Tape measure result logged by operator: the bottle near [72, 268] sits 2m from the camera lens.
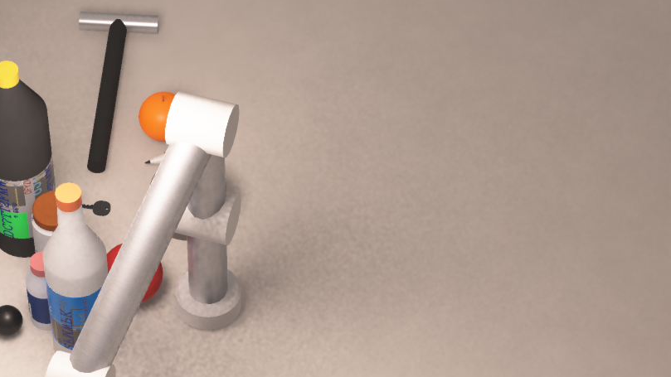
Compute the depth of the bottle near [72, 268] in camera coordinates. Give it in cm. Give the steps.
Distance = 200.0 cm (your figure)
There's nothing to calculate: the depth is 200.0 cm.
